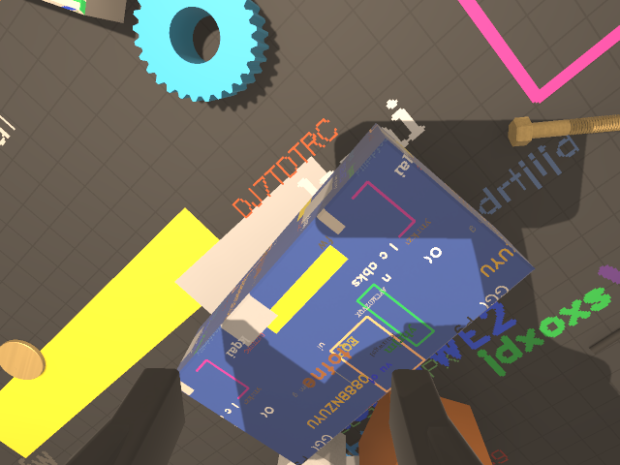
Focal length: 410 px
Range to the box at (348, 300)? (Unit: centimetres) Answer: 12.4 centimetres
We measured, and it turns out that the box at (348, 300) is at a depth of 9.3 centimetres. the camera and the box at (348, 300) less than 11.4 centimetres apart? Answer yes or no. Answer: yes
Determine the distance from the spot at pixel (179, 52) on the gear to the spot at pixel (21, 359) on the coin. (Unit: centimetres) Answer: 11.6 centimetres
